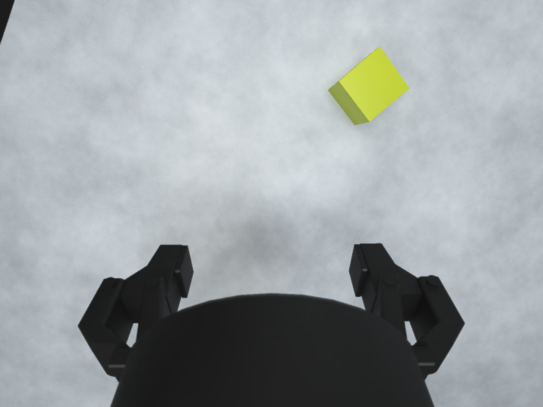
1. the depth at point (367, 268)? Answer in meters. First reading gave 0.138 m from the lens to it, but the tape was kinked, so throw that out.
In camera coordinates, point (367, 268) has a depth of 0.119 m.
